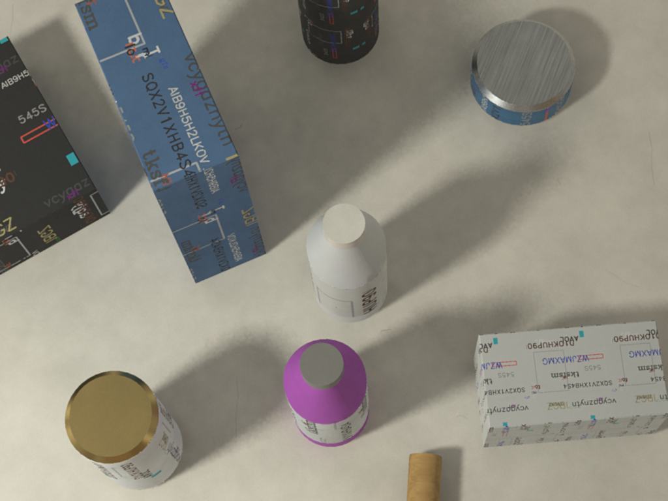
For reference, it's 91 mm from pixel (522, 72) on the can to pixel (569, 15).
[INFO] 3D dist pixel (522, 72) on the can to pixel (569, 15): 91 mm
